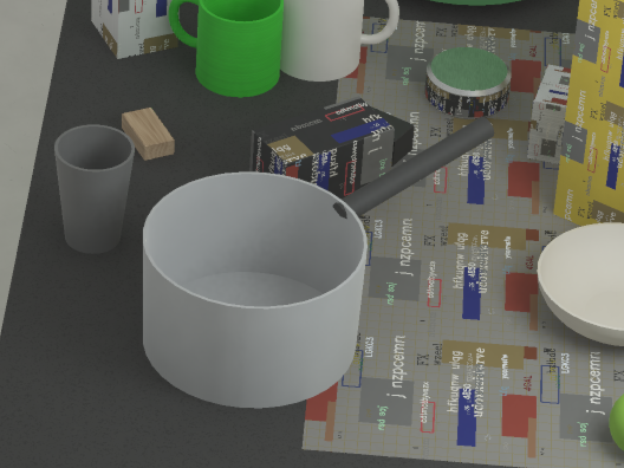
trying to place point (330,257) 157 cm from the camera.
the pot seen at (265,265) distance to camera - 313 cm
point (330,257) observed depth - 309 cm
